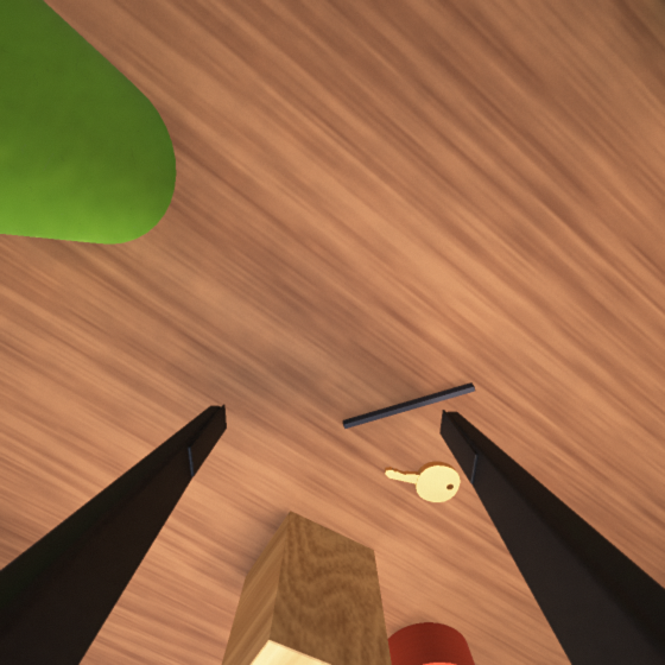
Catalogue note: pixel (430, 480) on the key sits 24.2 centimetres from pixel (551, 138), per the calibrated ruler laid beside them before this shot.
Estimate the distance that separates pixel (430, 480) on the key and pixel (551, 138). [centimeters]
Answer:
I get 24.2 centimetres.
